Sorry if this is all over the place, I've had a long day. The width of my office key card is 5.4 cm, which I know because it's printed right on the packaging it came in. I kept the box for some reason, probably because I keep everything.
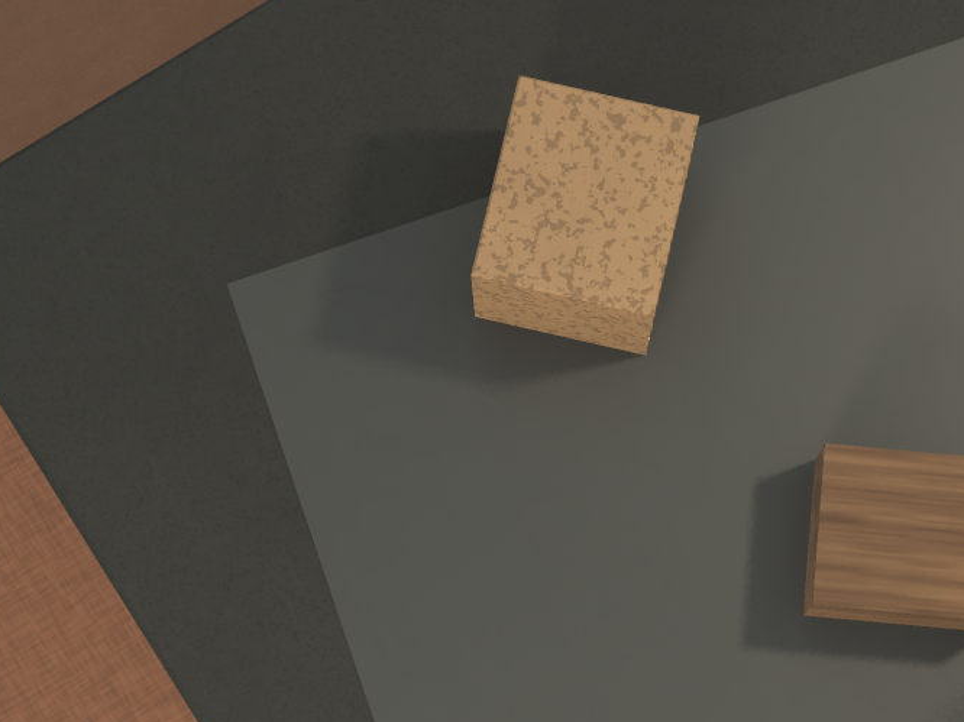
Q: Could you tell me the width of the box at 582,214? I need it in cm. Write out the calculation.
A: Distance from the camera: about 84.8 cm
Endpoints: (491, 194), (671, 235)
Apparent span = sqrt((671 - 491)^2 + (235 - 194)^2) = 185 px
Focal length: about 2690 px
Real span = distance from the camera * apparent span / focal length = 84.8 * 185 / 2690 = 5.8 cm
